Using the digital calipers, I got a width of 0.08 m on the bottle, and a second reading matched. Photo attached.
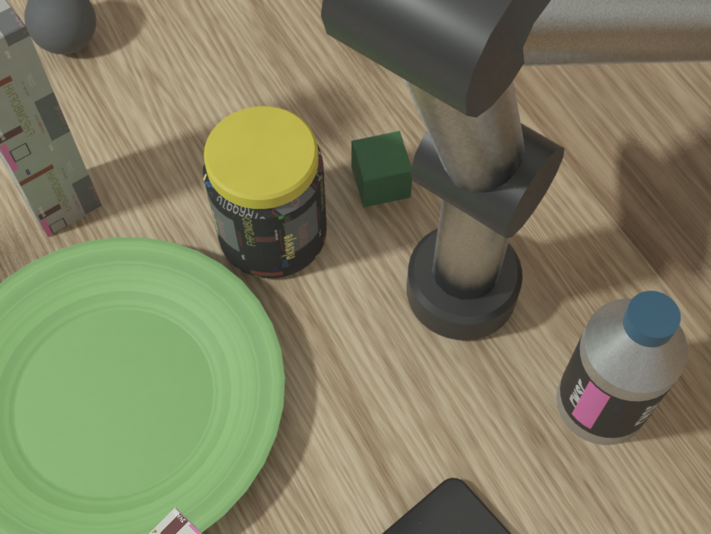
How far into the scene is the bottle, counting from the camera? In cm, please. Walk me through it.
Real span ~ 8.0 cm (from the question)
Edges: (581, 335), (663, 396)
Span in the image = sqrt((663 - 581)**2 + (396 - 335)**2) = 102 px
Focal length ~ 1010 px
Depth = focal length * real span / span in the image = 1010 * 8.0 / 102 = 79.2 cm
